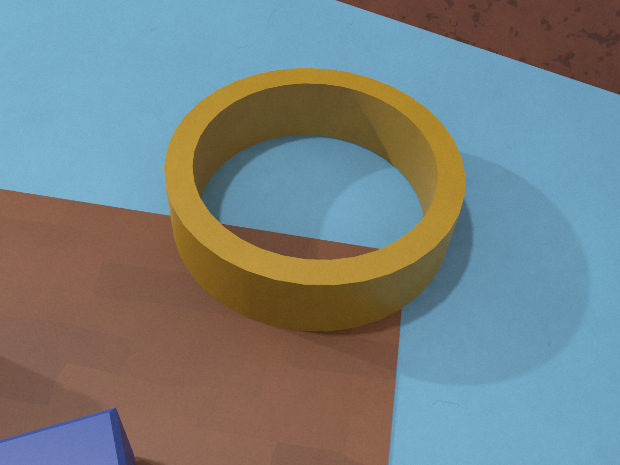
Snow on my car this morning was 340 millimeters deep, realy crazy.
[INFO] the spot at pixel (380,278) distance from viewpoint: 188 millimeters
